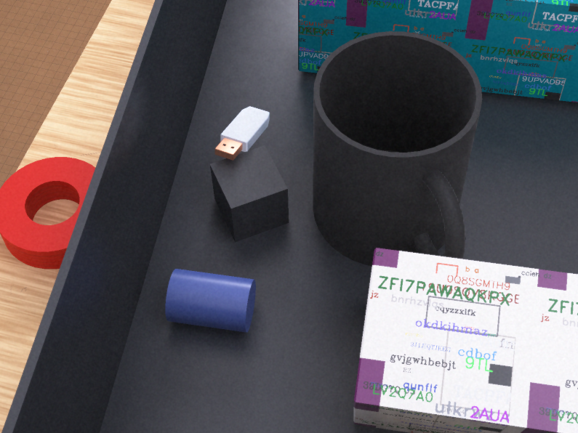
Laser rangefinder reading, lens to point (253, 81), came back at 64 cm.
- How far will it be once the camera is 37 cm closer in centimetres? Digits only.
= 27
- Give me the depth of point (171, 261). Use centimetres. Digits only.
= 56.1
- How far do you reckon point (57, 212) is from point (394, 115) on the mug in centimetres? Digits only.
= 21.1
